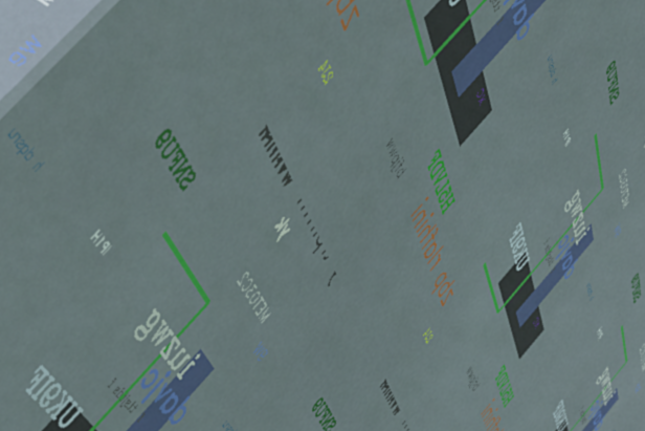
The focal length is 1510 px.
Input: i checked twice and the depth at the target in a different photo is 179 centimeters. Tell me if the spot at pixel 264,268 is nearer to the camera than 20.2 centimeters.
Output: Yes
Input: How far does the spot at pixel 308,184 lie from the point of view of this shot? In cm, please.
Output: 17.3 centimeters
